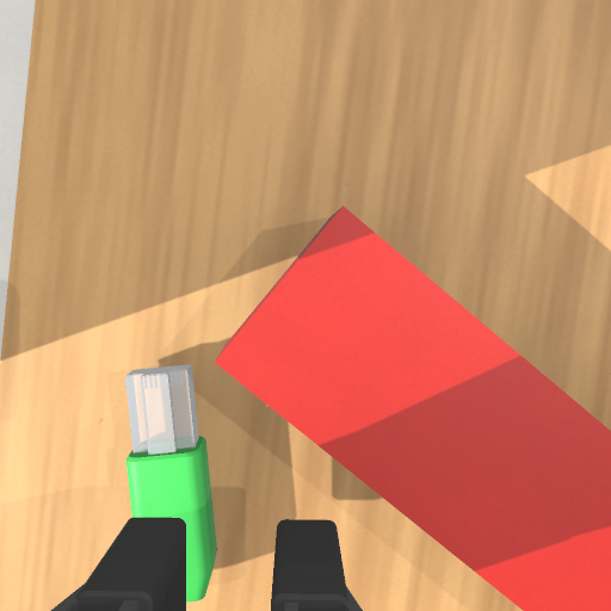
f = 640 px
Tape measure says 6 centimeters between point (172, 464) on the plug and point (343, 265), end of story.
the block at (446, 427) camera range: 13.4 centimeters.
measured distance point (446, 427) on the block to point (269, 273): 5.7 centimeters.
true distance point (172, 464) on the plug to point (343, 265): 6 centimeters.
